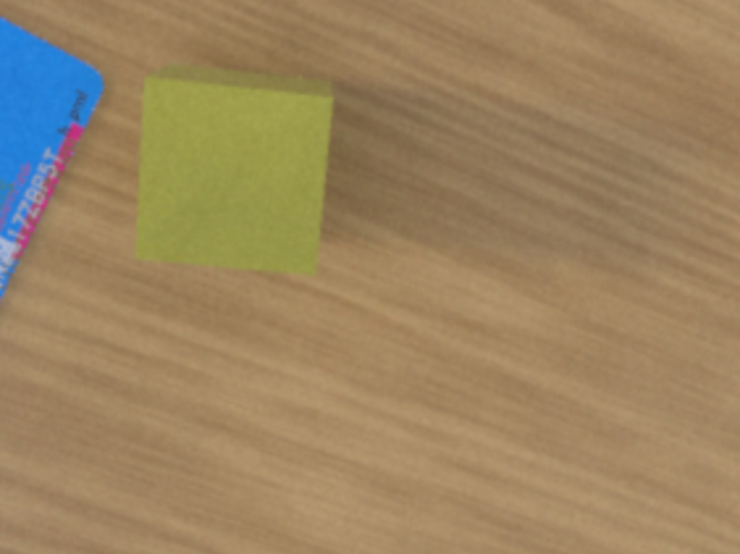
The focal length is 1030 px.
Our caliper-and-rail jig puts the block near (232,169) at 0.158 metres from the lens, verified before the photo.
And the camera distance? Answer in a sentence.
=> You said it's 0.158 metres.
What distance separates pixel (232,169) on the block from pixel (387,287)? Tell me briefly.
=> 0.046 metres
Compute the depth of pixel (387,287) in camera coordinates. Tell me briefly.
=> 0.193 metres from the camera.
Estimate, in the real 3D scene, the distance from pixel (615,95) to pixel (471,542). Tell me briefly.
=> Straight line: 0.093 metres.
